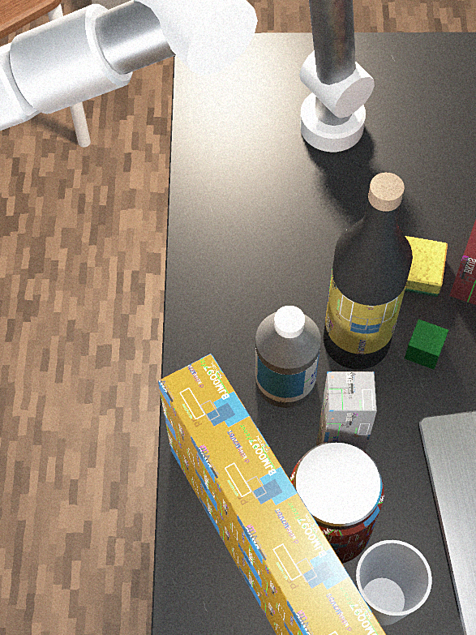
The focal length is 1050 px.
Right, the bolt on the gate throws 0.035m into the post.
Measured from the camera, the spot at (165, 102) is 2.412m away.
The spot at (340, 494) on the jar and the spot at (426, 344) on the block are 0.248m apart.
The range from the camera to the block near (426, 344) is 1.145m.
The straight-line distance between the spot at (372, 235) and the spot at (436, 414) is 0.27m.
